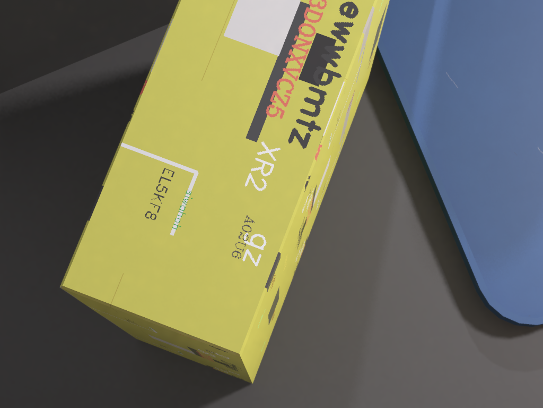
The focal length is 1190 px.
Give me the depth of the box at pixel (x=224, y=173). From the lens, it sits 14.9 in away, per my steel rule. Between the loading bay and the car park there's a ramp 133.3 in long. 14.9 in
